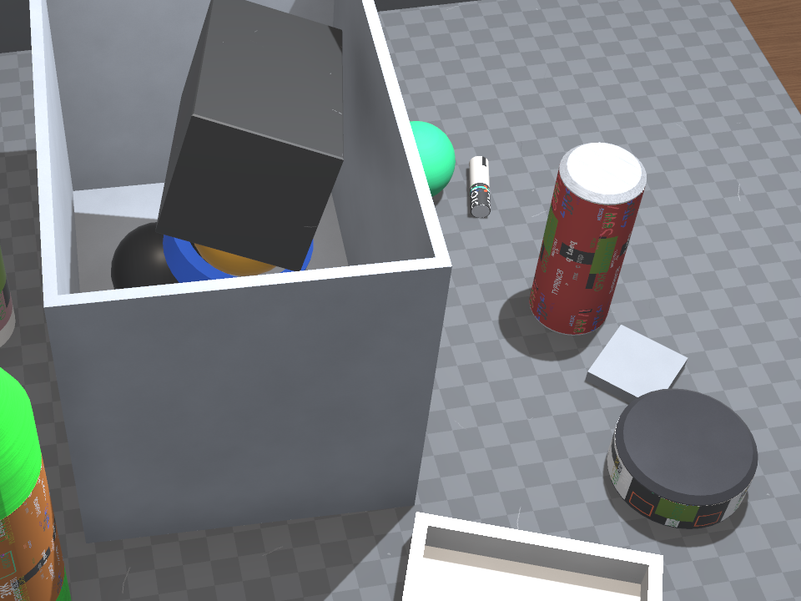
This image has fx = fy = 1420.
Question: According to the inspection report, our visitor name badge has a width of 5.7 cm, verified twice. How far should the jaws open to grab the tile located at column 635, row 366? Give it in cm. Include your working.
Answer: Distance ≈ 92.6 cm
Endpoints: (602, 351), (671, 387)
Size in the image = √((671 - 602)² + (387 - 351)²) = 78 px
Real size = distance · size in the image / focal length = 92.6 · 78 / 1420 = 5.1 cm
